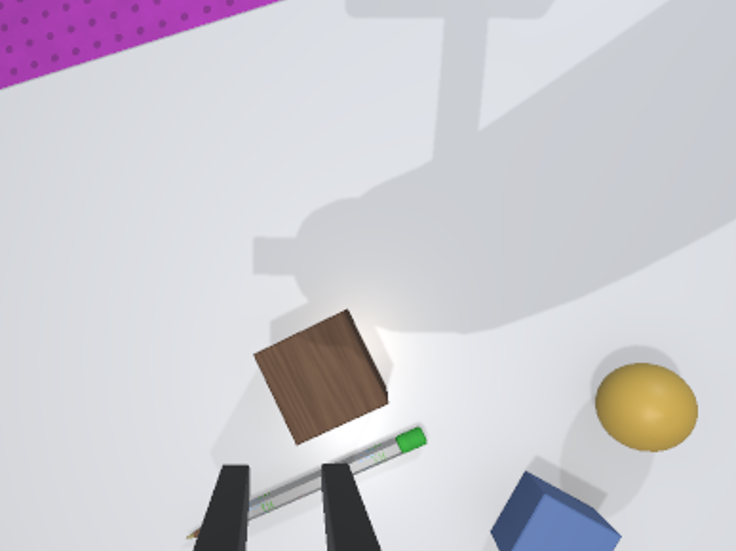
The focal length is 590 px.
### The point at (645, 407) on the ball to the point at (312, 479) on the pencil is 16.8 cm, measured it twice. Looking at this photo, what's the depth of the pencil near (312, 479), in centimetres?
32.3

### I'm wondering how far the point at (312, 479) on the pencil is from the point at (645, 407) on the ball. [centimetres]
16.8

